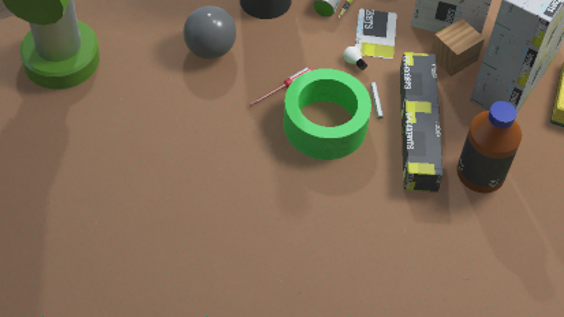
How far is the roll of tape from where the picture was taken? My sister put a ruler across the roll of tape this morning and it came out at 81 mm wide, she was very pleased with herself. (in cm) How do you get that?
Real size = 8.1 cm (from the question)
Edge pixels: (284, 114), (369, 114)
Apparent size = 369 - 284 = 85 px
Focal length ≈ 940 px
Depth = focal length · real size / apparent size = 940 · 8.1 / 85 = 89.6 cm
